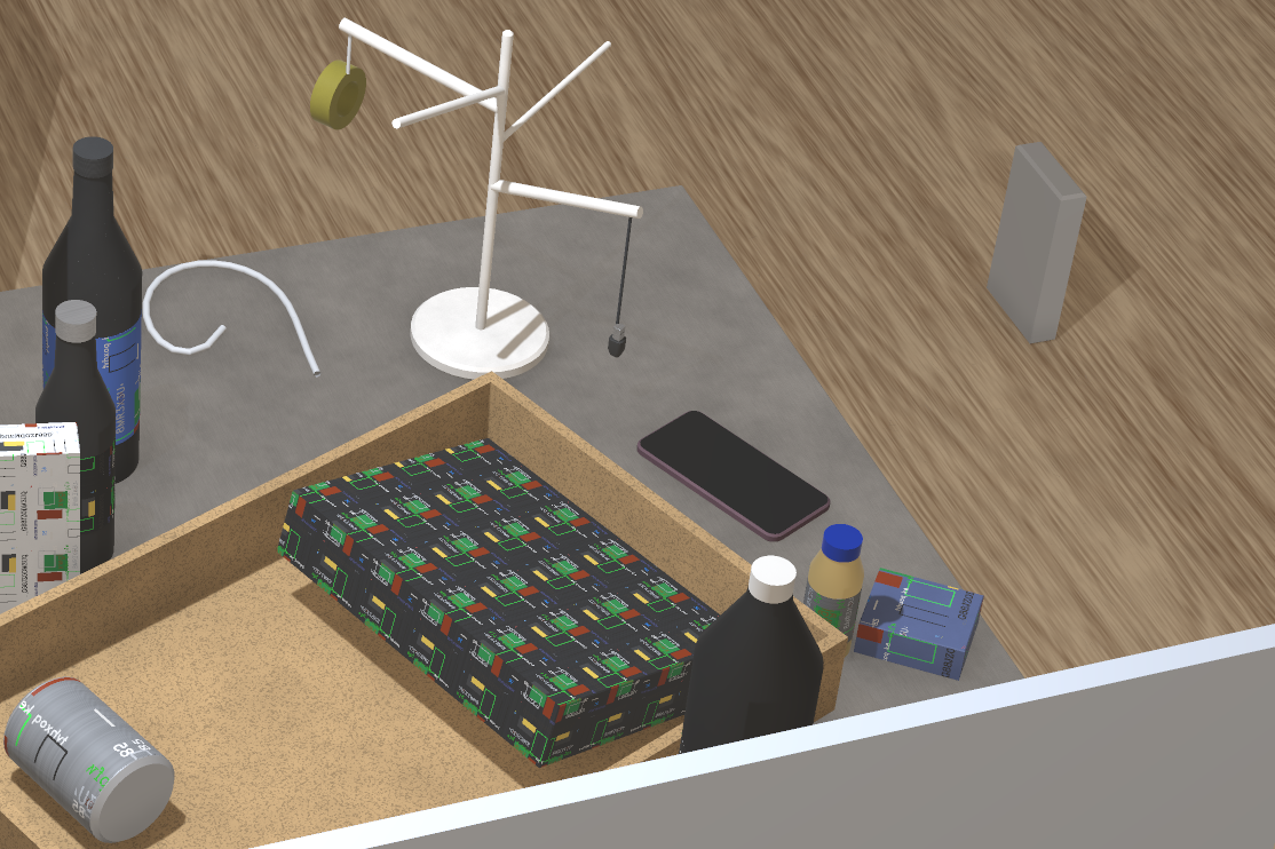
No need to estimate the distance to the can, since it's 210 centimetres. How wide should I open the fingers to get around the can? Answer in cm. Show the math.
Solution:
Distance from the camera = 210.0 cm (your figure)
Edge pixels: (53, 798), (123, 721)
Apparent span = sqrt((123 - 53)^2 + (798 - 721)^2) = 104 px
Focal length: about 3550 px
Real span = distance from the camera * apparent span / focal length = 210.0 * 104 / 3550 = 6.2 cm
